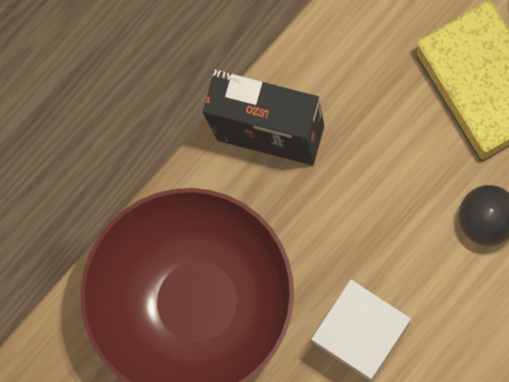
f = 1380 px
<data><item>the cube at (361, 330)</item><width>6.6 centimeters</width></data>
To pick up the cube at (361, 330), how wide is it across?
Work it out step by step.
True span = 6.6 cm, as given
So the width is 6.6 cm.
